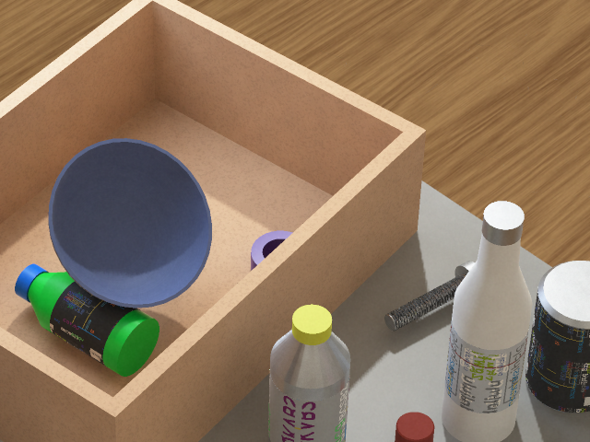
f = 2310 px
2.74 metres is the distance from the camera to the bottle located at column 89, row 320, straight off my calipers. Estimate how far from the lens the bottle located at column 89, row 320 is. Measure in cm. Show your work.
Depth ≈ 274.0 cm, as given
So the depth is 274.0 cm.
